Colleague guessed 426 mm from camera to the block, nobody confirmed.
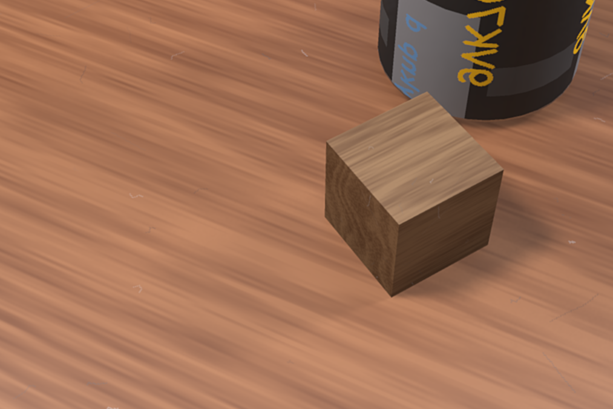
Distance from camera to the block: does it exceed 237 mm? Yes.
